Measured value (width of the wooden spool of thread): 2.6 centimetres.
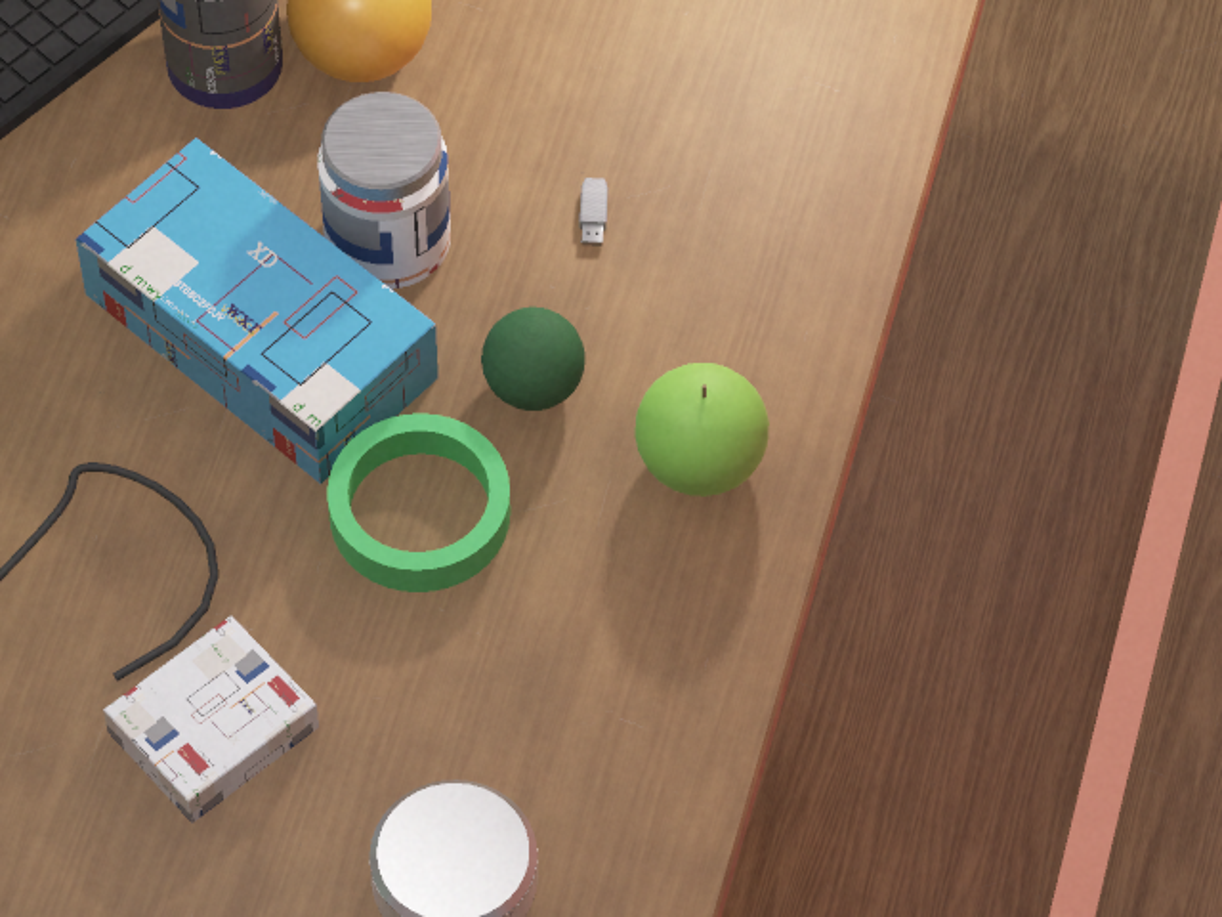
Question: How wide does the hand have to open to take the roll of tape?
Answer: 10 centimetres

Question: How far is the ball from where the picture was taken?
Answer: 217 centimetres

